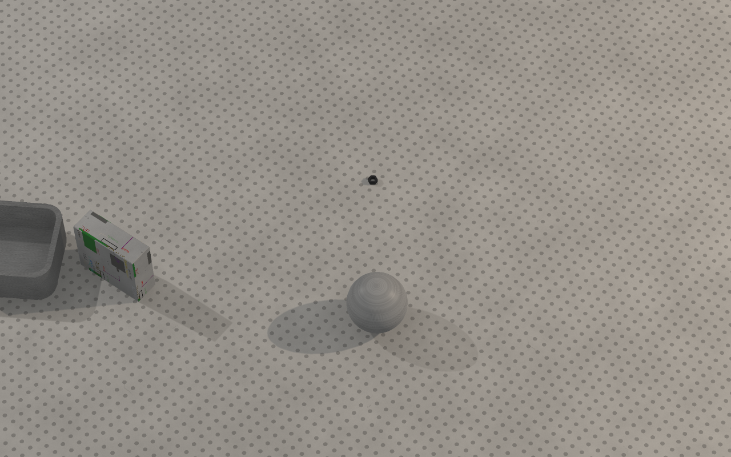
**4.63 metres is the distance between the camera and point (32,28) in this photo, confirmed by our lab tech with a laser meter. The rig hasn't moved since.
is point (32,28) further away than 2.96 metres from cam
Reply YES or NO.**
YES

